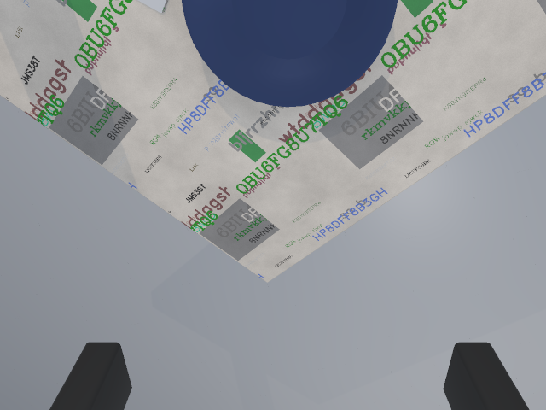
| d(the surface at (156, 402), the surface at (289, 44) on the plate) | 223 centimeters |
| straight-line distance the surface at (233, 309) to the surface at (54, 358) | 100 centimeters |
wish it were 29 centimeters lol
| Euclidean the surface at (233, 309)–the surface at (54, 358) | 100 centimeters |
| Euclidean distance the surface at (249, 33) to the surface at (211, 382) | 193 centimeters |
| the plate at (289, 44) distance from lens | 33 centimeters |
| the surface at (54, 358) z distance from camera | 194 centimeters |
